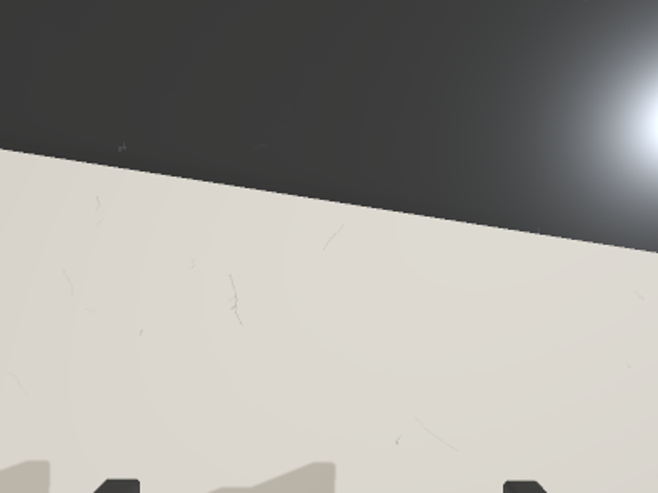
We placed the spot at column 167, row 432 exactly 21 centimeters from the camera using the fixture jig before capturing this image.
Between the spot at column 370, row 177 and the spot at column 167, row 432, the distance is 11 centimeters.
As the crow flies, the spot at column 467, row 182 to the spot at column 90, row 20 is 14 centimeters.
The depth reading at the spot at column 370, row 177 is 21 centimeters.
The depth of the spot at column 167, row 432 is 21 centimeters.
